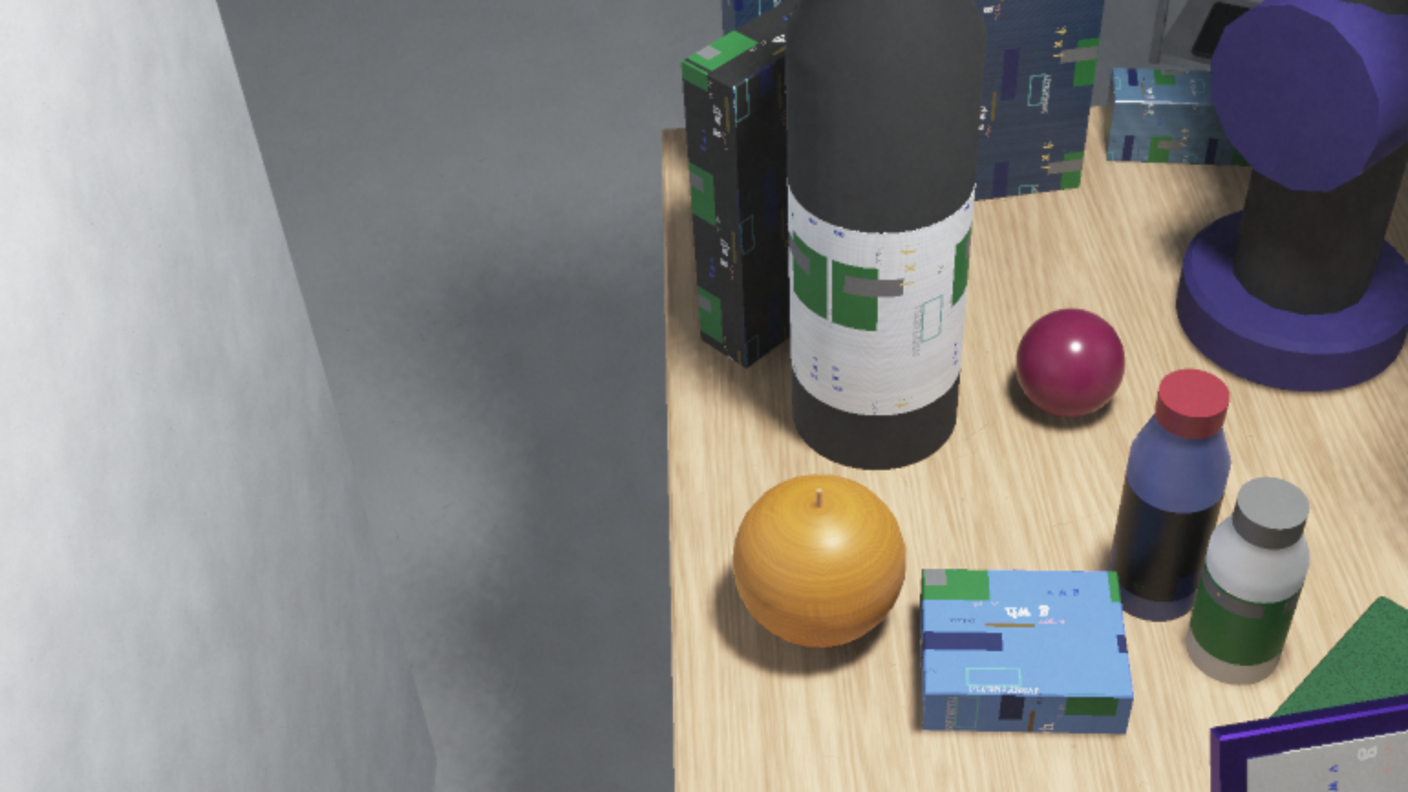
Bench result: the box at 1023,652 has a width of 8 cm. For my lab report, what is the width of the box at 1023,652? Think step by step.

Actual size ≈ 8.0 cm, as given
Answer: 8.0 cm
